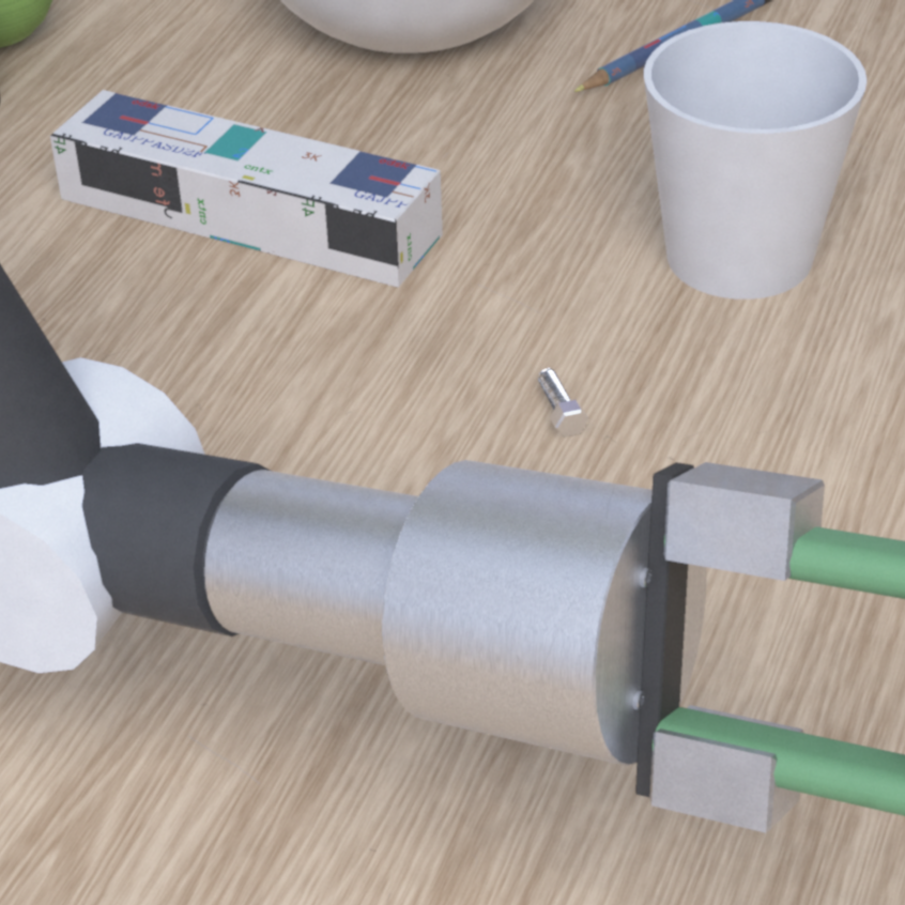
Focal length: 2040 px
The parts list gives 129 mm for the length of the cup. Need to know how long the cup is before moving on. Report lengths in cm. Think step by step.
True size ≈ 12.9 cm (as stated)
So the length is 12.9 cm.
